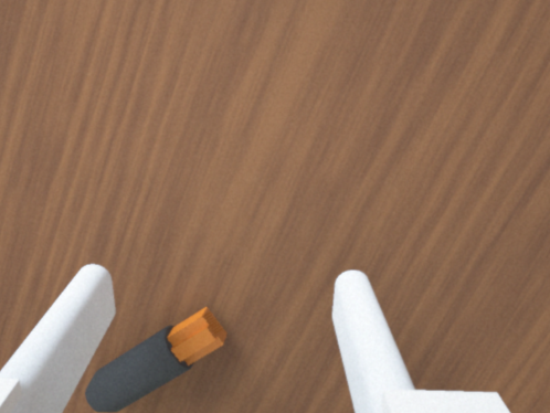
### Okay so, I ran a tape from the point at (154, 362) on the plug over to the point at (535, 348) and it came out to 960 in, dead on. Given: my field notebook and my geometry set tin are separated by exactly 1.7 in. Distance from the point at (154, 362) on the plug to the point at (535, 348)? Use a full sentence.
Roughly 4.7 in. The 960 in figure must have the wrong number or unit.

